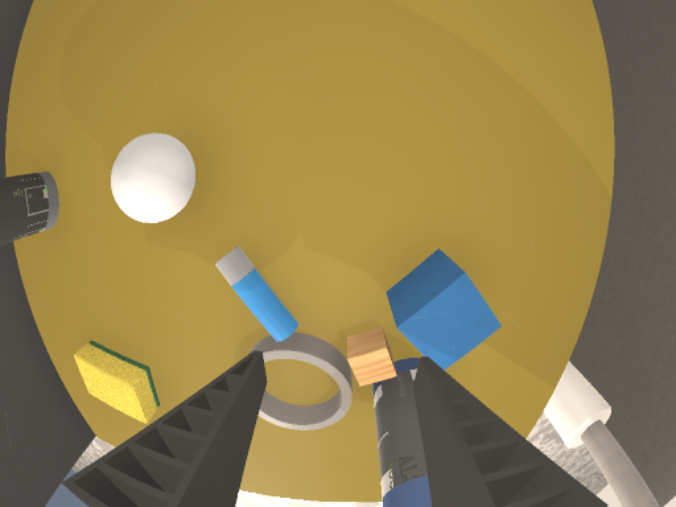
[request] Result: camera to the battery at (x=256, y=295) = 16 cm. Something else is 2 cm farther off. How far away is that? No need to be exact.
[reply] Going by the figure you gave, it's 18 cm.
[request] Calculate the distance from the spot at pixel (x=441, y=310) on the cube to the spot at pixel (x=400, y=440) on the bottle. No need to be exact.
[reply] Measured point to point, the spot at pixel (x=441, y=310) on the cube and the spot at pixel (x=400, y=440) on the bottle are 8 cm apart.
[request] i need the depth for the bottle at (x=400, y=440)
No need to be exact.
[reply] The distance from the camera to the bottle at (x=400, y=440) is 13 cm.
